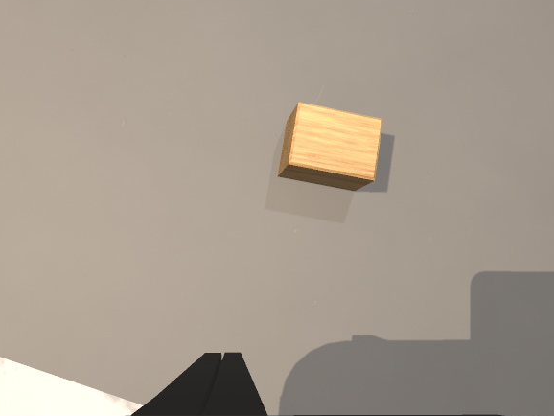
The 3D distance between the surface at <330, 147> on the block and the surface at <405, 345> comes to 10.7cm.
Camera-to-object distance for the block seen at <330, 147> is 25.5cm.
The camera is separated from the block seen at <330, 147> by 25.5cm.
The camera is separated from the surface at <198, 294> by 27.2cm.
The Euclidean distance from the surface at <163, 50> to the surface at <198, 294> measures 12.2cm.
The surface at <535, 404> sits 29cm from the camera.
